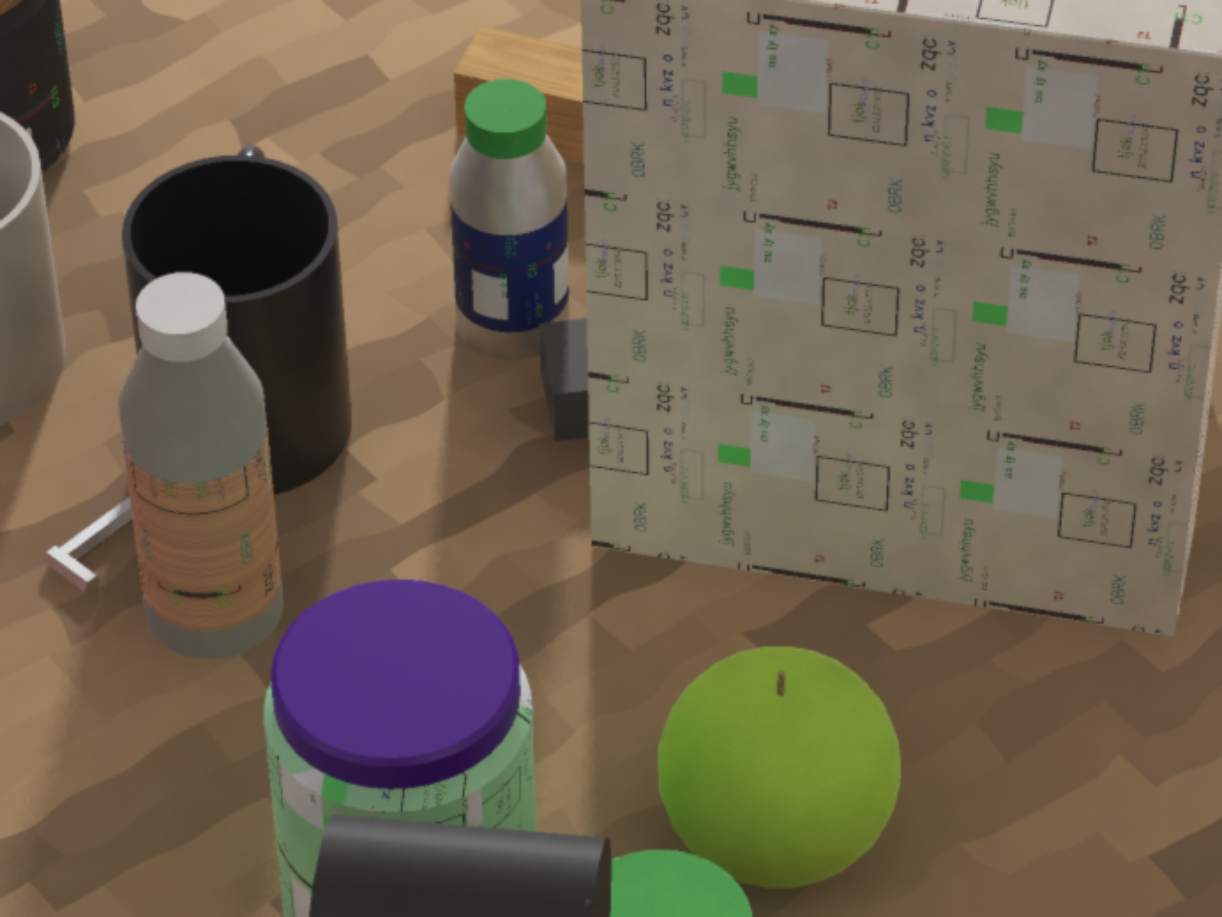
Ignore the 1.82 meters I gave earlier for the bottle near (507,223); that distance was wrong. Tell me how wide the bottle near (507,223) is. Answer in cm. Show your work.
Distance from the camera ≈ 165.8 cm
Endpoints: (452, 221), (565, 218)
Span in pixels = √((565 - 452)² + (221 - 218)²) = 113 px
Focal length ≈ 4430 px
Physical span = distance from the camera × span in pixels / focal length = 165.8 × 113 / 4430 = 4.2 cm
